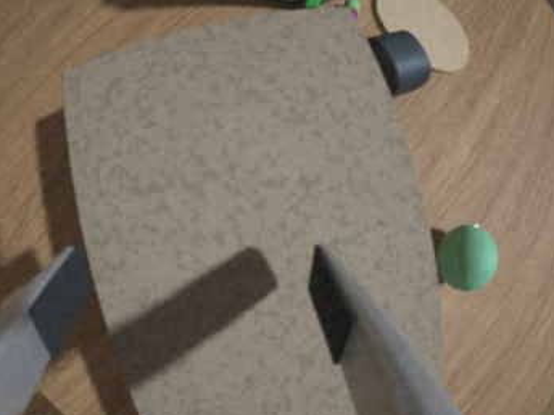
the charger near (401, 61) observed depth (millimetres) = 148
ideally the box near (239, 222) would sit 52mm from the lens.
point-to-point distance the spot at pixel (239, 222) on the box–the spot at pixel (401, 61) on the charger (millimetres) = 126
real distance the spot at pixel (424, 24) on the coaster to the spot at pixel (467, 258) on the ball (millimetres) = 175
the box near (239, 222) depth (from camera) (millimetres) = 113
